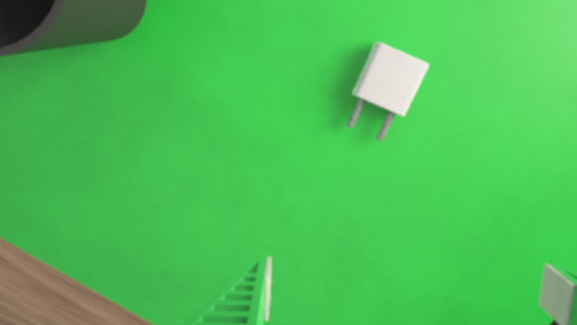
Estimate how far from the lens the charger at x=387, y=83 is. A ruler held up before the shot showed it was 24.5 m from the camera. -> I think there's been a mix-up: it looks like 24.5 centimetres, not 24.5 m.
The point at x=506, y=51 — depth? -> Maybe 25 centimetres.
